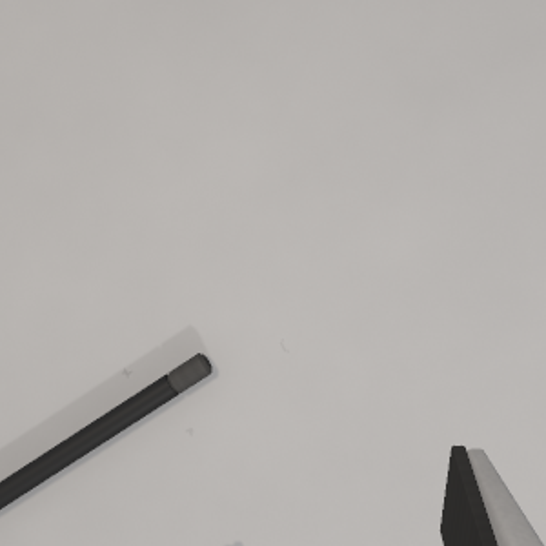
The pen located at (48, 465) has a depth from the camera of 9.3 inches.
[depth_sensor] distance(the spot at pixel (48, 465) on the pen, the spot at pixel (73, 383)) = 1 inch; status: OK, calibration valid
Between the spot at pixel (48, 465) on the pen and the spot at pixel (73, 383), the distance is 1 inch.
